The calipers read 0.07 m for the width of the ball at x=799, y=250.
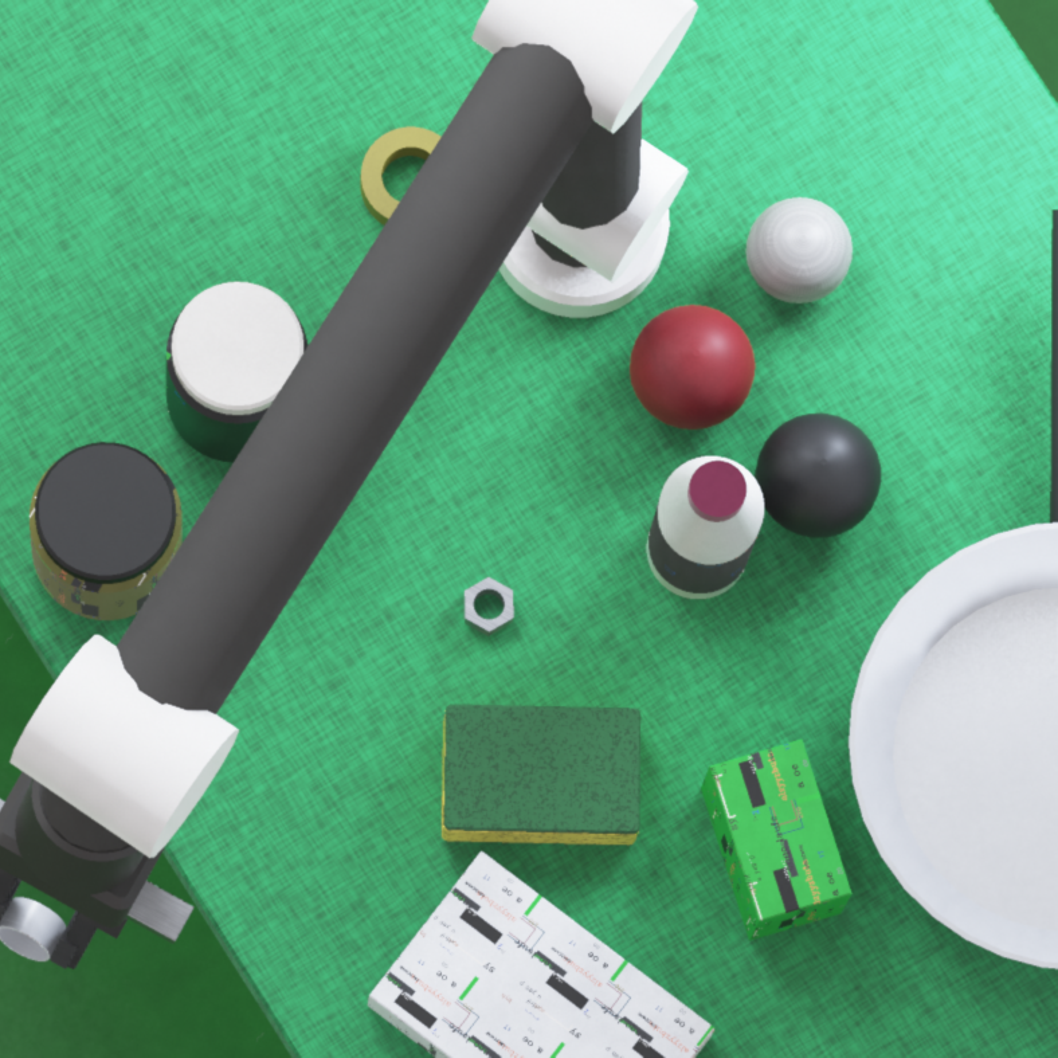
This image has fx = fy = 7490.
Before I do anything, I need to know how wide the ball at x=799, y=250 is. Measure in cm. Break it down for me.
Actual size ≈ 7.0 cm (as stated)
No estimate is needed, so the answer is 7.0 cm.
